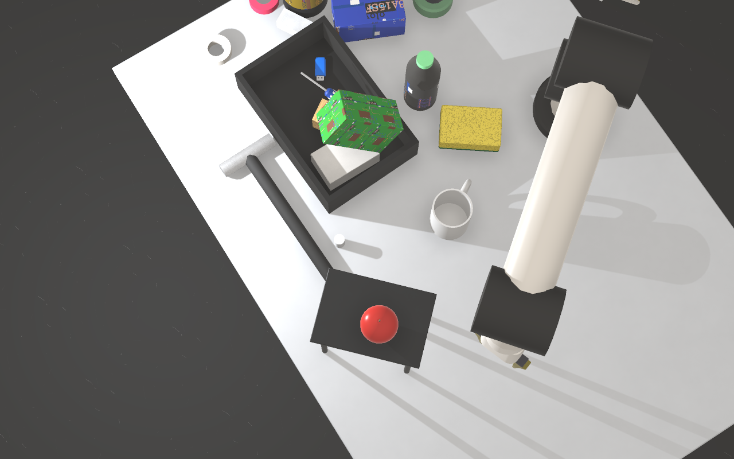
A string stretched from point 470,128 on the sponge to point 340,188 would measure 0.27 m.
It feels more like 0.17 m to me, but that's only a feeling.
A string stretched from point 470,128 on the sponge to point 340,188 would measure 0.27 m.
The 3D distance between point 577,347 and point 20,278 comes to 1.48 m.
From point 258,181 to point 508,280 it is 0.63 m.
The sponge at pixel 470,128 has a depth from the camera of 2.37 m.
